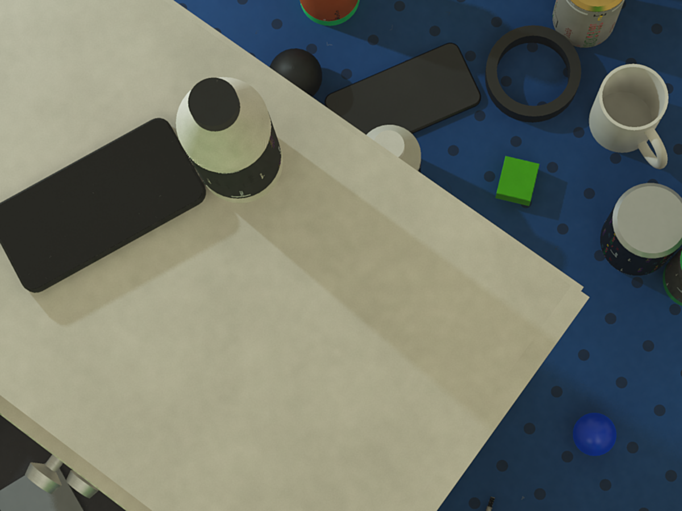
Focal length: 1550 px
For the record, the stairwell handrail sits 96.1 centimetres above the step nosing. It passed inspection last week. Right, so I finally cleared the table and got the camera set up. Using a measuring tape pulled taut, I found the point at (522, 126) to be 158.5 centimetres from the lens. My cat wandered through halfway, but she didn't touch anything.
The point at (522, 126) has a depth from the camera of 158.5 centimetres.
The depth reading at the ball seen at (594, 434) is 148.4 centimetres.
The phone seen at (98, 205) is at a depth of 103.8 centimetres.
